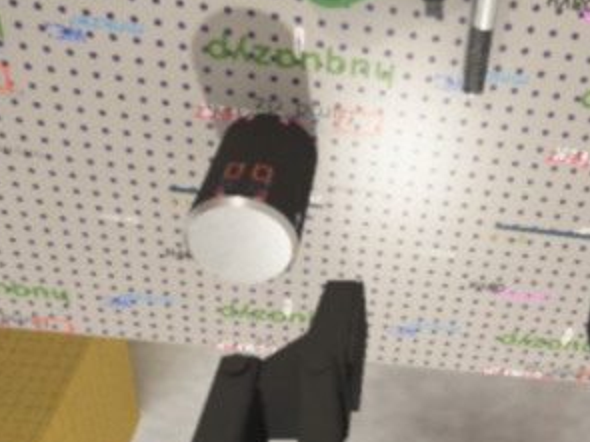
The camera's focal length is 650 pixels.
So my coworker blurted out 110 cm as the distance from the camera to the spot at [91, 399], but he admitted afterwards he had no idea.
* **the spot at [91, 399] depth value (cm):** 169.5
